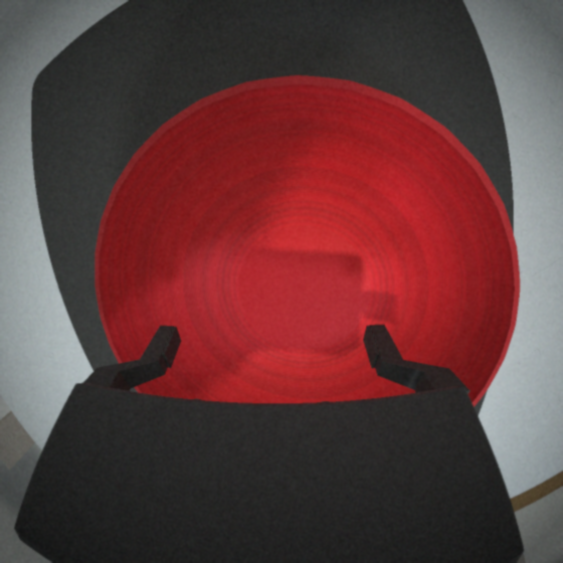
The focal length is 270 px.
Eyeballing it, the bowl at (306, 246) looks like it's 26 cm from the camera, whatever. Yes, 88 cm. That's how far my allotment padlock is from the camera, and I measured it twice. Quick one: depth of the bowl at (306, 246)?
13.5 cm
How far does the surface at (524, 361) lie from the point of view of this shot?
13.8 cm
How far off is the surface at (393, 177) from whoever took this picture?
9.8 cm
